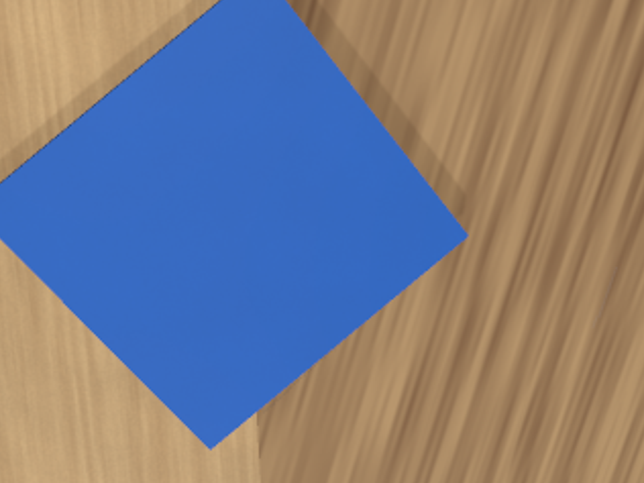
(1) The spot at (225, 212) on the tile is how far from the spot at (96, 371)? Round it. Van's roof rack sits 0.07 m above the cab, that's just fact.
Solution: 0.05 m.
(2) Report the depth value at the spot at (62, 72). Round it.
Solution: 0.17 m.
